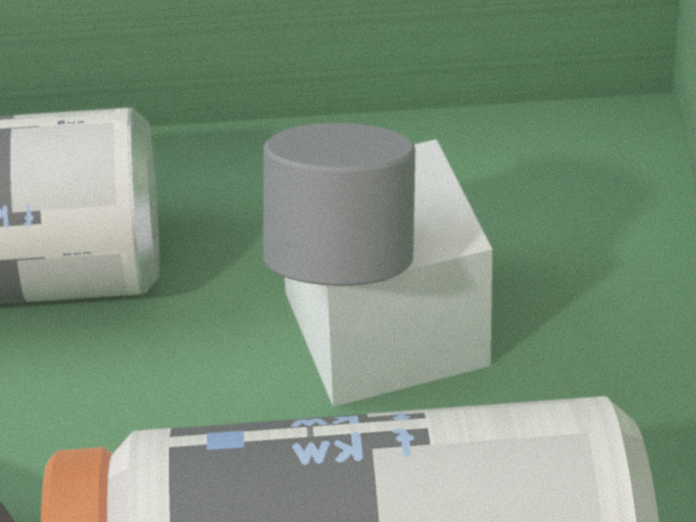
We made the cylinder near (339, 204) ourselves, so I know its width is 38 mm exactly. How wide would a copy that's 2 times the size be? That would be 76 mm.
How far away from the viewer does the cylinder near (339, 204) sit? Depth: 634 mm.
